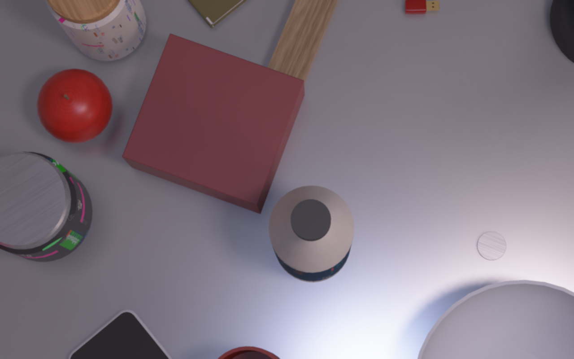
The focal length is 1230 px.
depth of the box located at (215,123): 1.05 m
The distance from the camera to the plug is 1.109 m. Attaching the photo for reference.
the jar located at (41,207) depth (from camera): 1.002 m
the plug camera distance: 1.109 m
